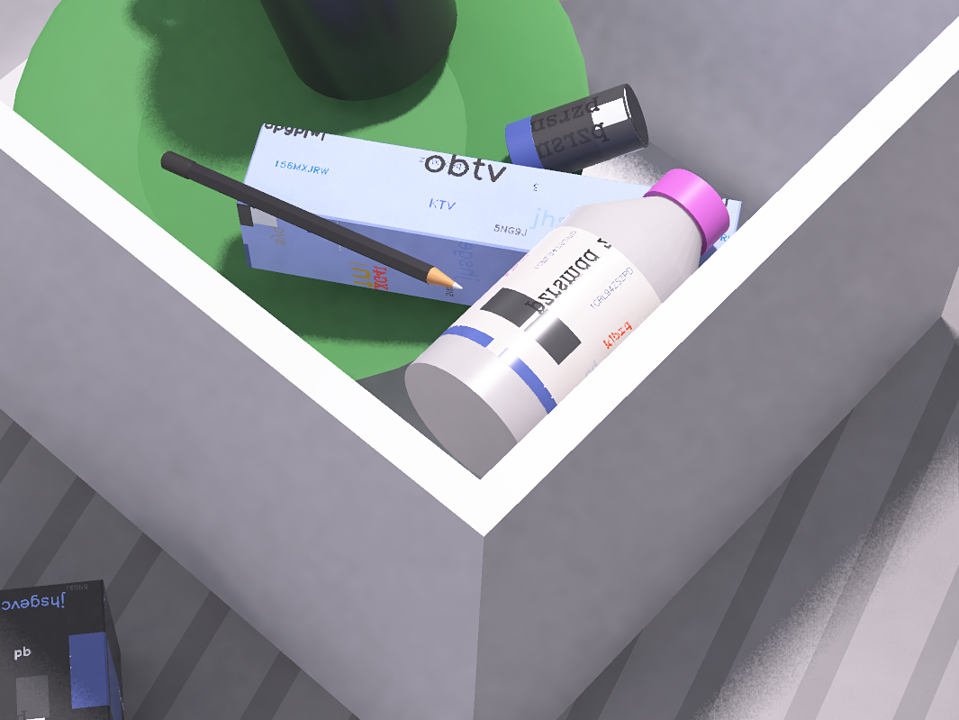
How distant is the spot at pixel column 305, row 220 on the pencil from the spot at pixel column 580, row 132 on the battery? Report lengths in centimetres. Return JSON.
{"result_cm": 11.7}
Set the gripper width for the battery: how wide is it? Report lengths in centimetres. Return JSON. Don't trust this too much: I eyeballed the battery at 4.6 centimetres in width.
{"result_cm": 2.6}
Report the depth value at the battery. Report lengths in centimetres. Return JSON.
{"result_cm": 89.1}
